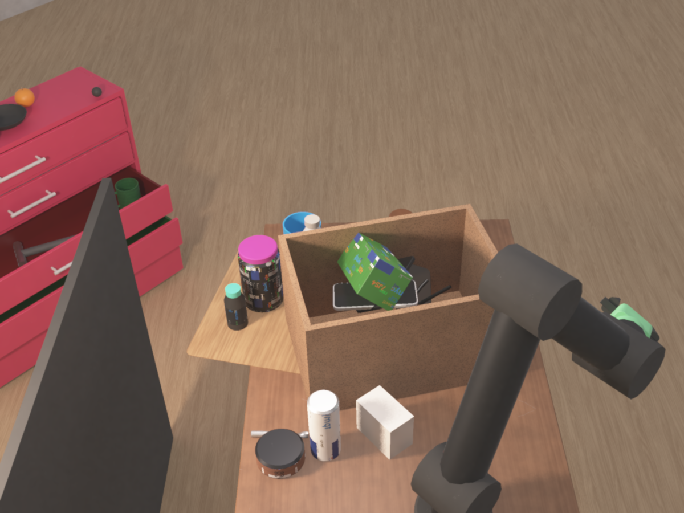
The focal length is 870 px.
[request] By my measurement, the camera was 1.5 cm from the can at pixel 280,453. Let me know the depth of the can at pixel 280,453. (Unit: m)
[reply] It looks closer to 1.5 metres, so I'd double-check that 1.5 cm.
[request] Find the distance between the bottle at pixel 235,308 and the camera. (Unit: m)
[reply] 1.7 metres.
